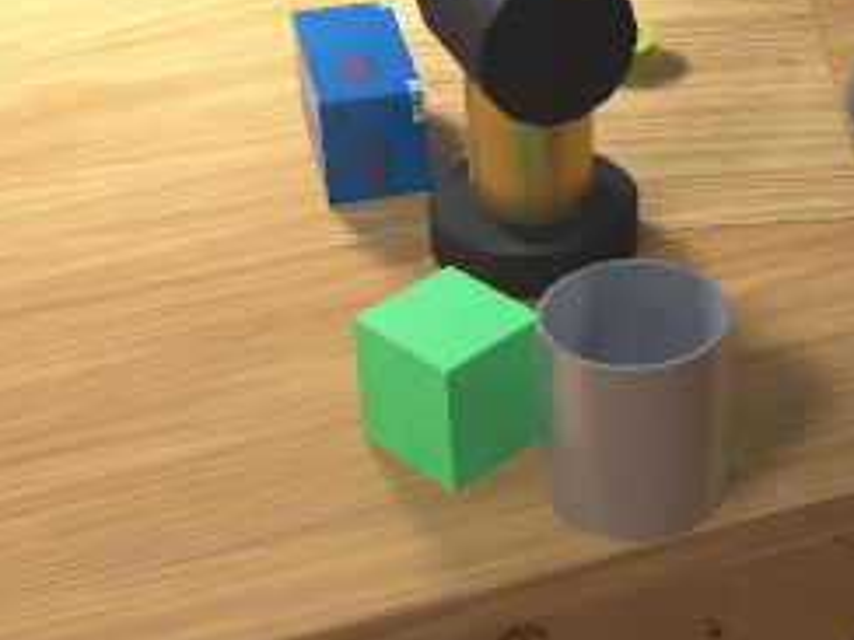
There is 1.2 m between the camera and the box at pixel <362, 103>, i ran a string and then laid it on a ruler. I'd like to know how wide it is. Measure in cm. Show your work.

Depth = 120.0 cm (from the question)
Edges: (302, 110), (420, 93)
Apparent size = sqrt((420 - 302)^2 + (110 - 93)^2) = 119 px
Focal length: about 2260 px
Actual size = depth * apparent size / focal length = 120.0 * 119 / 2260 = 6.3 cm
